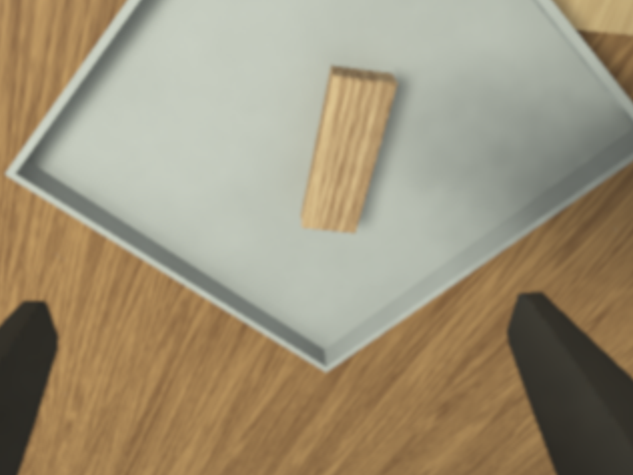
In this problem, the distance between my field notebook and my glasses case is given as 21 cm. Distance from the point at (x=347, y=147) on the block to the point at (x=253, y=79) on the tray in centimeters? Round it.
6
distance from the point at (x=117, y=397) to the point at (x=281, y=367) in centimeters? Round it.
13
